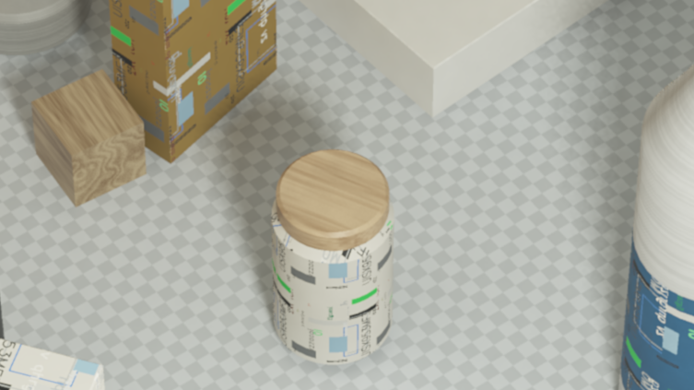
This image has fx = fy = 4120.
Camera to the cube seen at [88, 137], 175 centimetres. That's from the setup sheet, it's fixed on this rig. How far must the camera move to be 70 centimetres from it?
105 centimetres
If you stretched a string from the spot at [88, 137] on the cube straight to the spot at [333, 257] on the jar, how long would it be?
about 15 centimetres
